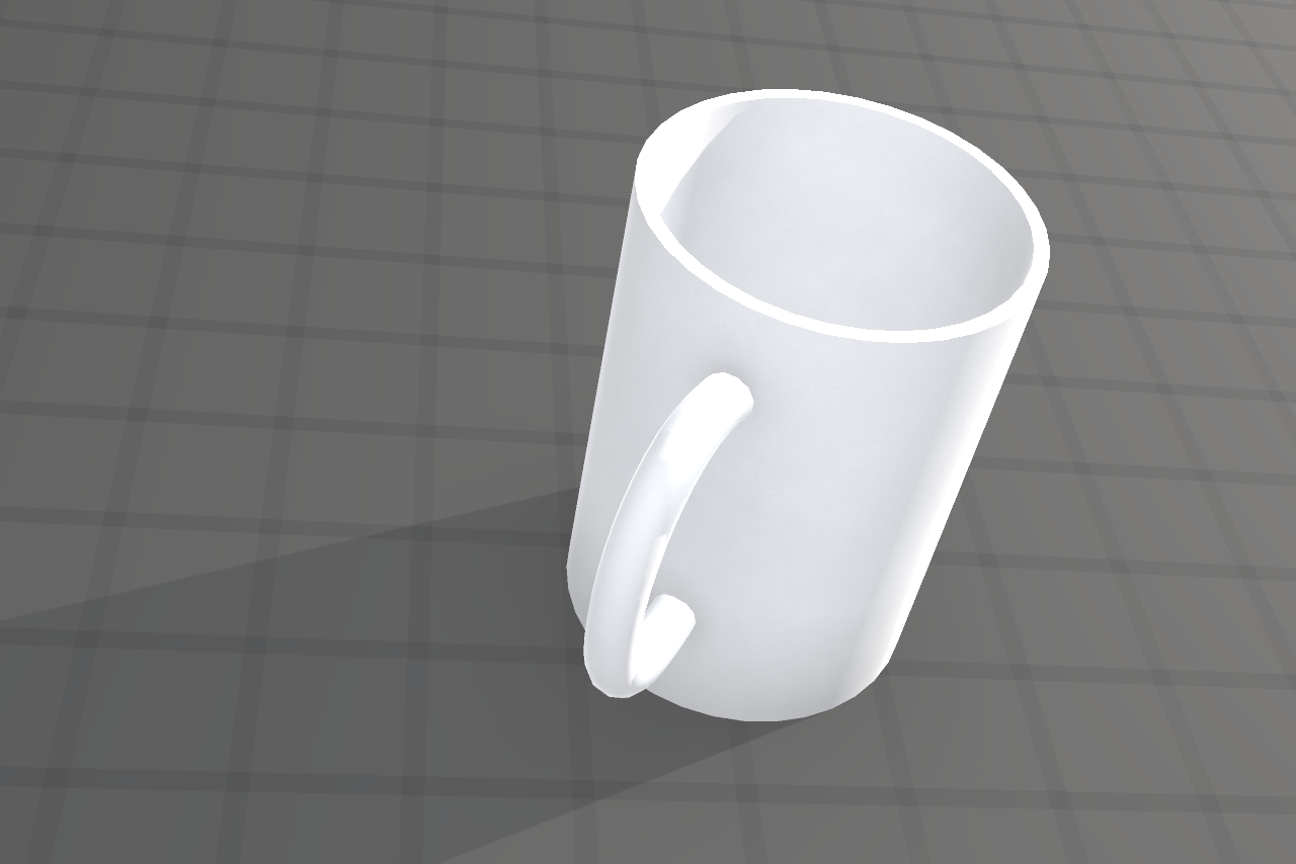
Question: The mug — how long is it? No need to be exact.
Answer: about 0.13m

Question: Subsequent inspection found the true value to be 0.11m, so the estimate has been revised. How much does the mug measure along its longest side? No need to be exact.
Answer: 0.11m

